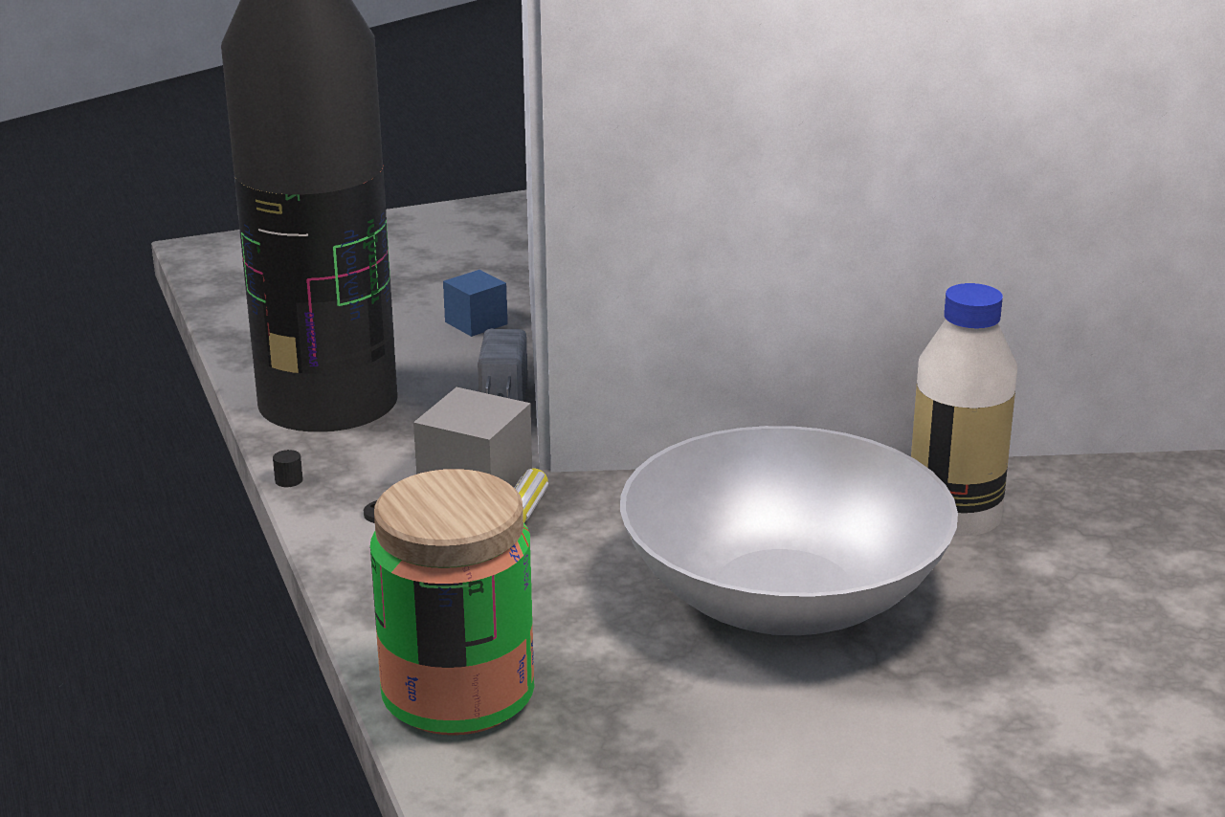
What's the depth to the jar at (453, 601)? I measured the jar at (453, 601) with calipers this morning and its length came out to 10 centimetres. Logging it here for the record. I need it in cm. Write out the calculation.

Real size = 10.0 cm (as stated)
Opposite edges: (447, 470), (457, 734)
Size in pixels = √((457 - 447)² + (734 - 470)²) = 264 px
Focal length ≈ 1900 px
Distance = focal length · real size / size in pixels = 1900 · 10.0 / 264 = 72.0 cm
